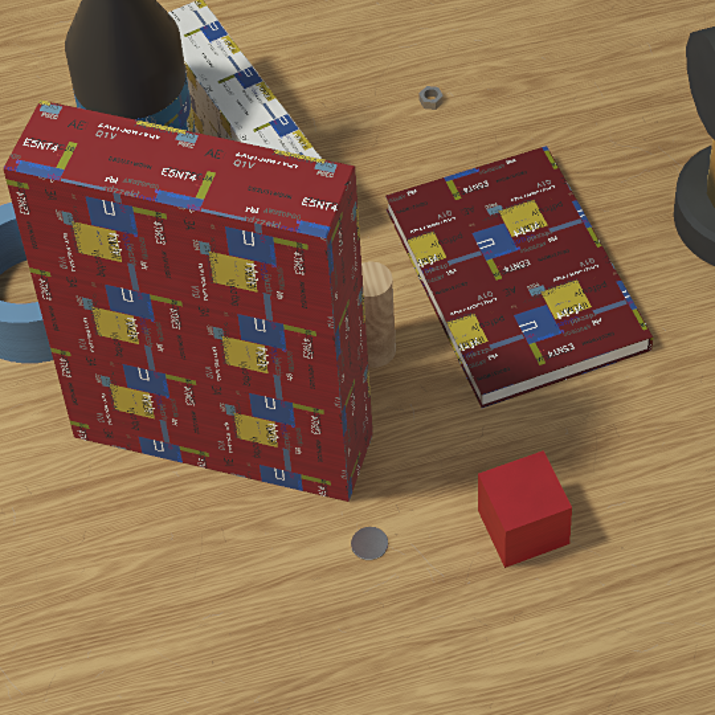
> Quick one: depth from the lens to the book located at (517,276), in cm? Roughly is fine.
150
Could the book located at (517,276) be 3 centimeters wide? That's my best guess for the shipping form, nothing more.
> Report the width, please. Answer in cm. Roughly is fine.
13
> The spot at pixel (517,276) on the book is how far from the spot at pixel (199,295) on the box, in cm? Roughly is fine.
31
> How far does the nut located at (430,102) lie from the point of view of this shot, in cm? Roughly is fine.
161
